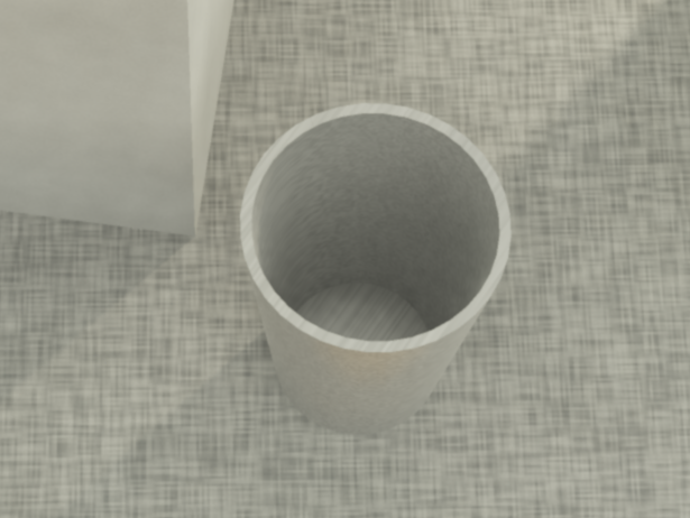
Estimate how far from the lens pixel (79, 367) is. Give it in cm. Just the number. 72.9
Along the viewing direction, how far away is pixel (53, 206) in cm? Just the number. 74
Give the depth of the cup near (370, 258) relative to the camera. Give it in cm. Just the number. 72.5
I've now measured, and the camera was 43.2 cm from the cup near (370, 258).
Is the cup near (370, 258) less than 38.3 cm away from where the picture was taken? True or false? false
